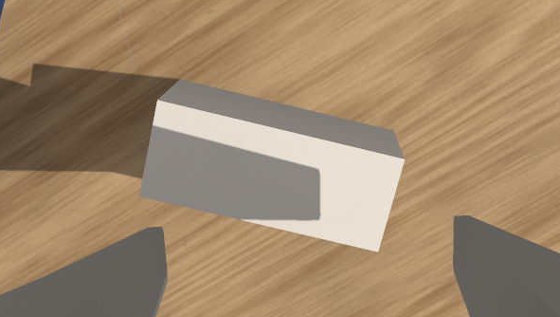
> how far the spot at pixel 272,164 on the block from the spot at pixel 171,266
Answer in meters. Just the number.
0.056
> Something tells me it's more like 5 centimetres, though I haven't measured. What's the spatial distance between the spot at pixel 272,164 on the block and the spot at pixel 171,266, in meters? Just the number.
0.056
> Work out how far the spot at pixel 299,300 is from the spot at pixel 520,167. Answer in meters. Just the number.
0.071
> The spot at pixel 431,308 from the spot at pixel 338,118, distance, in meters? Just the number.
0.062
